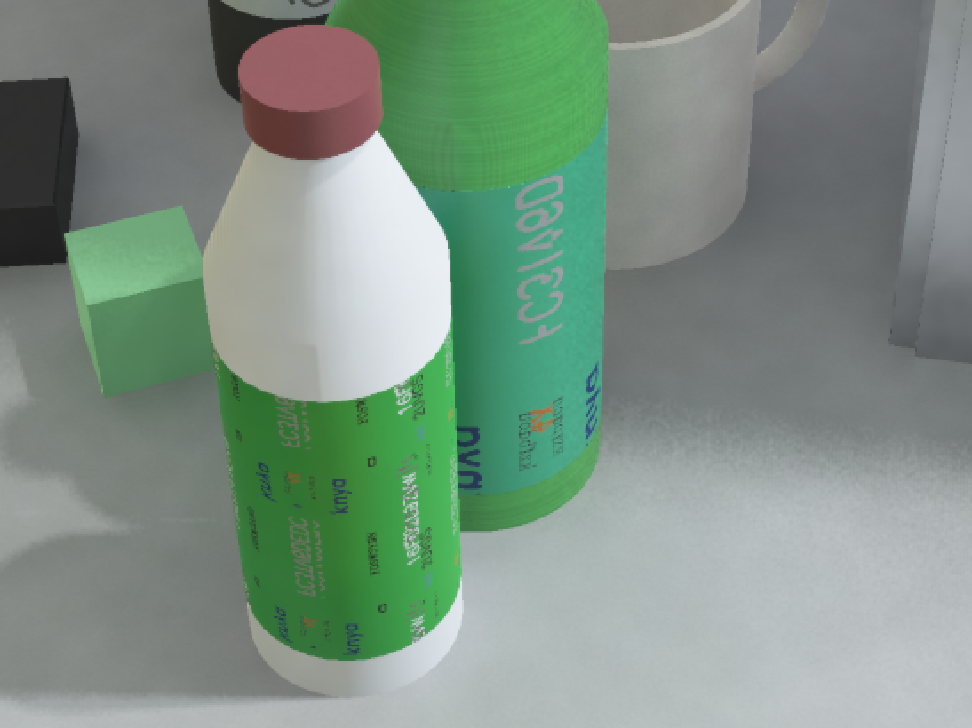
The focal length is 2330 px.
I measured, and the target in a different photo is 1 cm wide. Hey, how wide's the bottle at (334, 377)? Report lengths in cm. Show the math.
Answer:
Depth ≈ 53.0 cm
Edges: (216, 366), (452, 355)
Size in pixels = √((452 - 216)² + (366 - 355)²) = 236 px
Actual size = depth × size in pixels / focal length = 53.0 × 236 / 2330 = 5.4 cm
